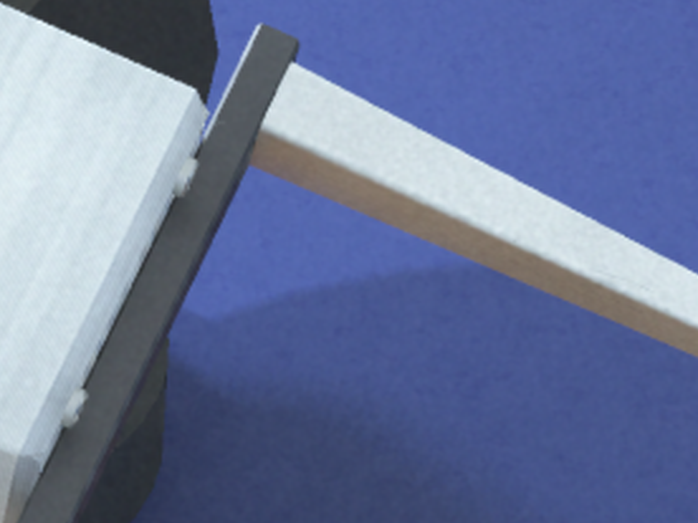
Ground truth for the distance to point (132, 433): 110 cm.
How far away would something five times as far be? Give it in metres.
Going by the figure you gave, it's 5.5 meters.
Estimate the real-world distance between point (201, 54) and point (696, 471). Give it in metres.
I get 0.164 meters.
